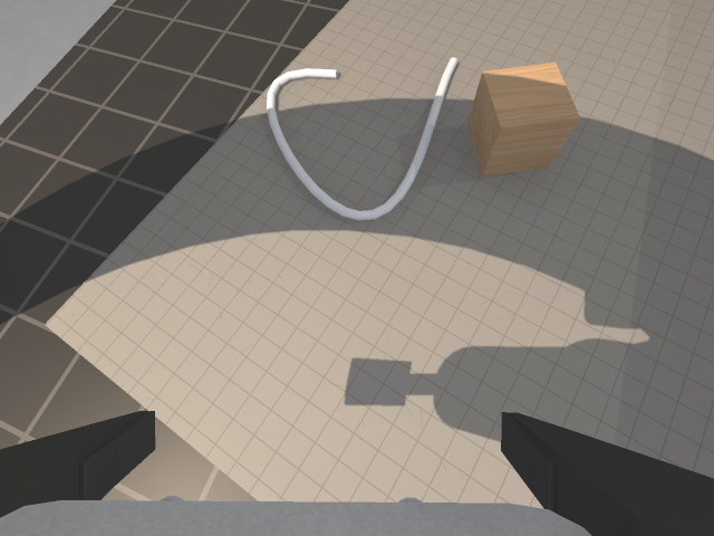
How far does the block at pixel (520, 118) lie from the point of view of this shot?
Seen from the camera, the block at pixel (520, 118) lies at a depth of 22.2 cm.
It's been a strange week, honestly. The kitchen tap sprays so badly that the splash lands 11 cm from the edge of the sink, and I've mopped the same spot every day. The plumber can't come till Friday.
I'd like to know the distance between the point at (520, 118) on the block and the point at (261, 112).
Between the point at (520, 118) on the block and the point at (261, 112), the distance is 19.4 cm.
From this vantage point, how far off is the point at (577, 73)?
Measured from the camera, the point at (577, 73) is 29.6 cm away.
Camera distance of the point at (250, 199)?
The camera is separated from the point at (250, 199) by 26.8 cm.
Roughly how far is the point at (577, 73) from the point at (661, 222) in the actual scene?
A string stretched from the point at (577, 73) to the point at (661, 222) would measure 13.8 cm.
